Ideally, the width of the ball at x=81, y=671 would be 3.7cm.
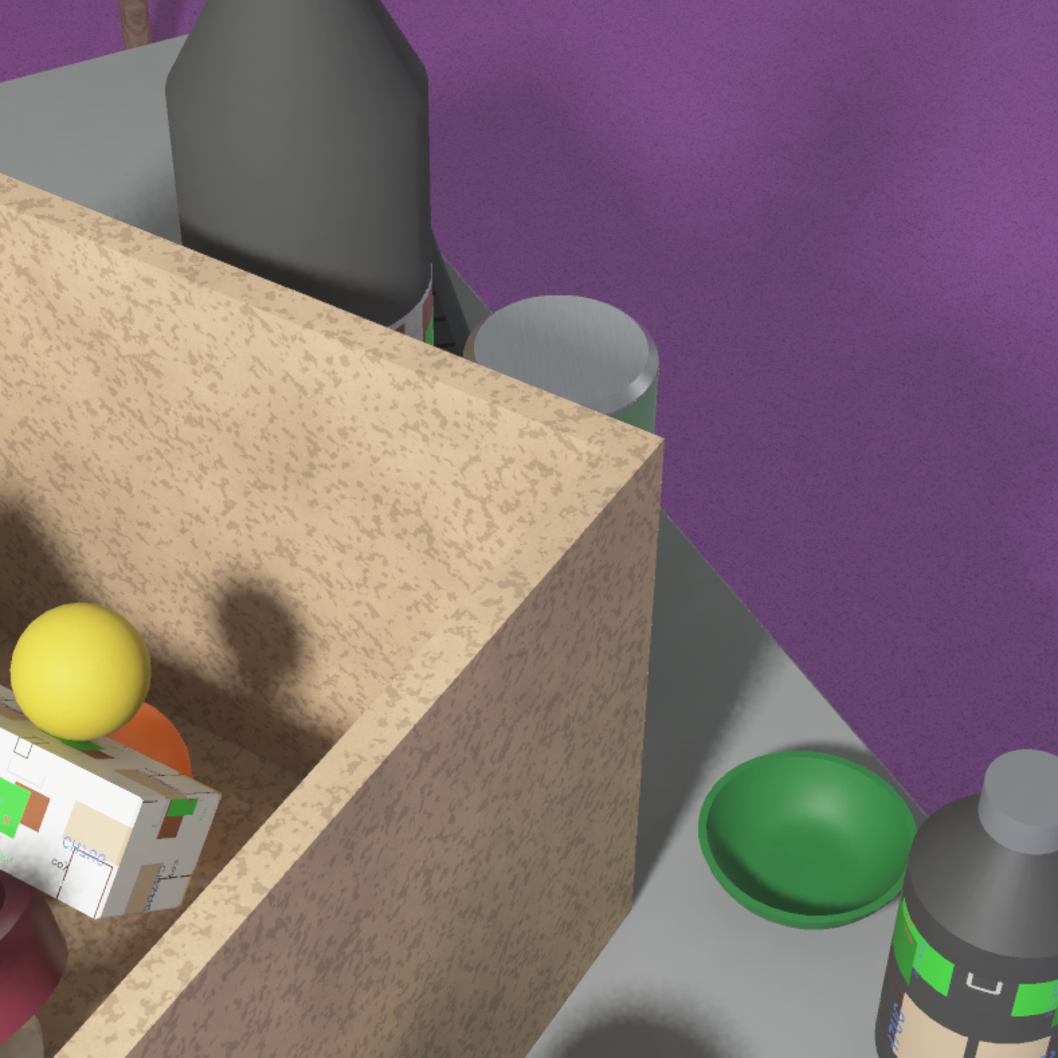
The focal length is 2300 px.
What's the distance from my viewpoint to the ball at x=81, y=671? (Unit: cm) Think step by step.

Actual size ~ 3.9 cm
Edges: (31, 720), (129, 622)
Apparent size = sqrt((129 - 31)**2 + (720 - 622)**2) = 139 px
Distance from the camera = focal length * actual size / apparent size = 2300 * 3.9 / 139 = 64.5 cm
